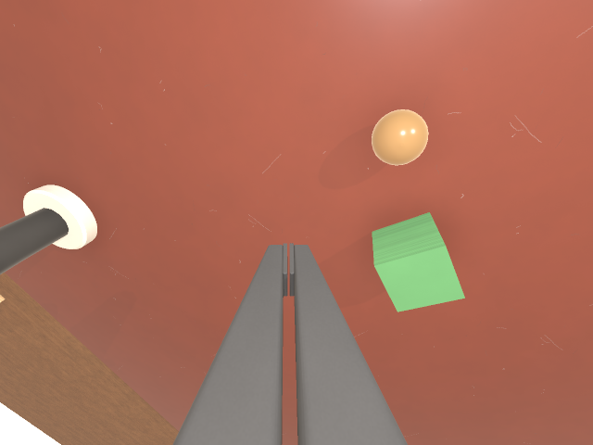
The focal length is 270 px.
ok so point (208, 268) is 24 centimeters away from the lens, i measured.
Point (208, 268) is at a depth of 24 centimeters.
